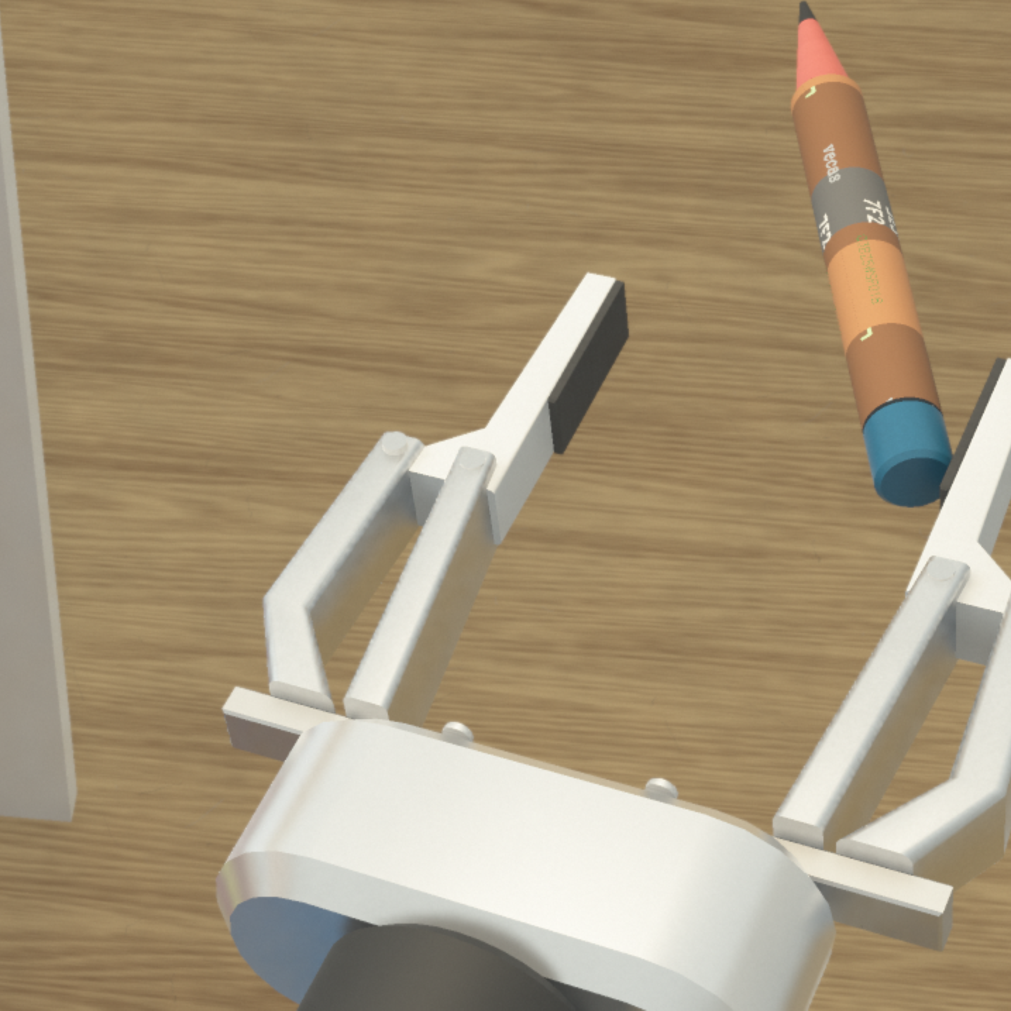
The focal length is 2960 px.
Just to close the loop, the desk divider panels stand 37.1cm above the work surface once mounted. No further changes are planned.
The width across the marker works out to 1.3cm.
